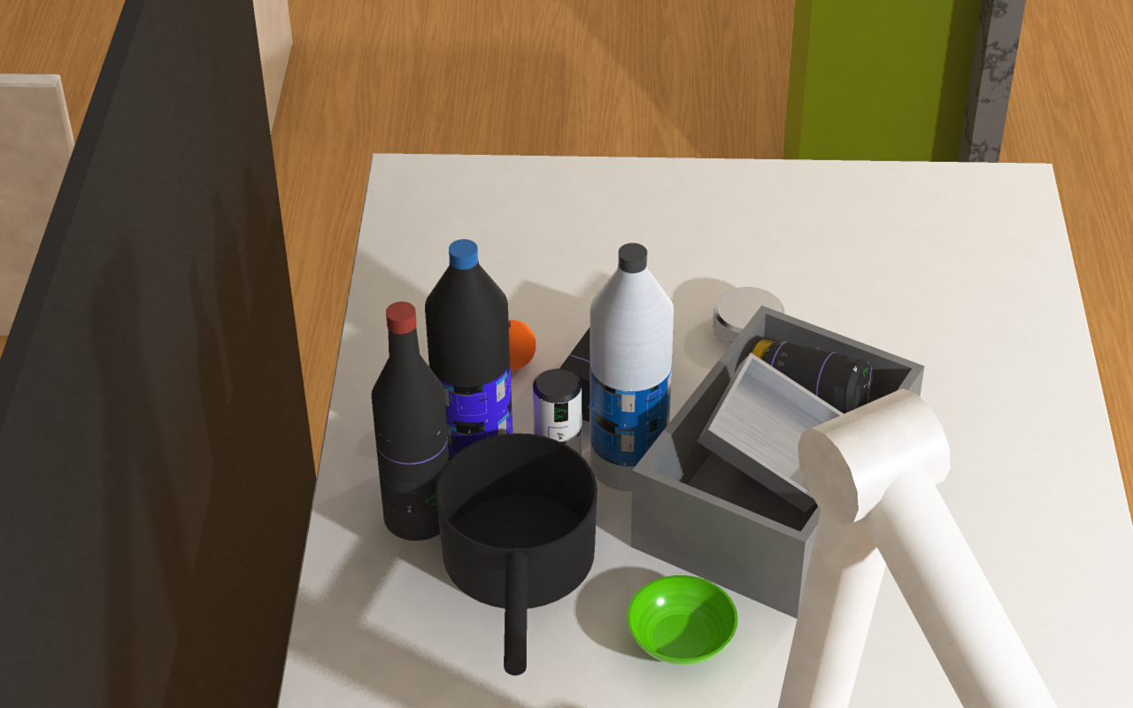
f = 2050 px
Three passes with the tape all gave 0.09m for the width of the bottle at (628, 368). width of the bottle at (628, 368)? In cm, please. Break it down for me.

Actual span: about 9.0 cm (your figure)
Answer: 9.0 cm
